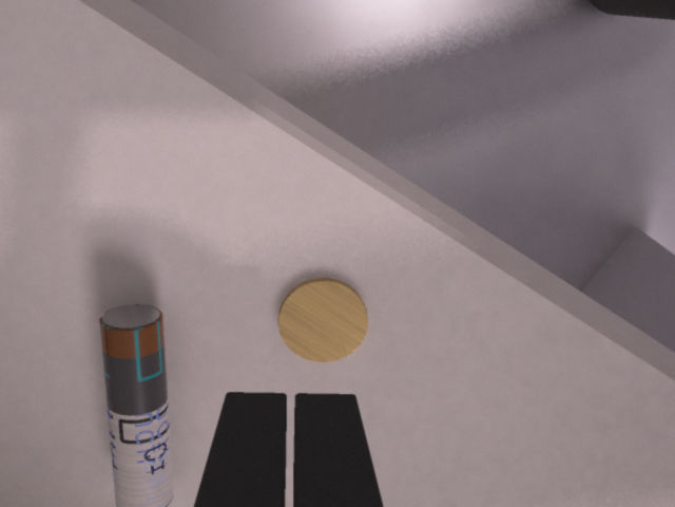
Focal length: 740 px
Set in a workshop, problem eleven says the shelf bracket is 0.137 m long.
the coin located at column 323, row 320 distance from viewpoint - 0.173 m
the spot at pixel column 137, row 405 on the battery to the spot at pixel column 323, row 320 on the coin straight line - 0.047 m
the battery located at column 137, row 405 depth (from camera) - 0.166 m
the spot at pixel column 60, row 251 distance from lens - 0.167 m
